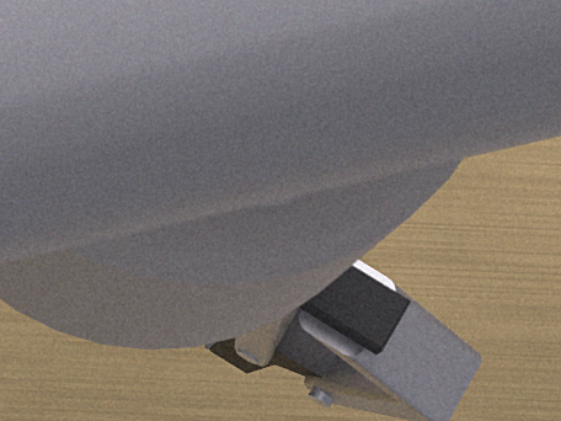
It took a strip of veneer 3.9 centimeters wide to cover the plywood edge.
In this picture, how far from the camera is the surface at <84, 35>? 18.9 centimeters from the camera.
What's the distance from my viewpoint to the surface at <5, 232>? 20.6 centimeters or so.
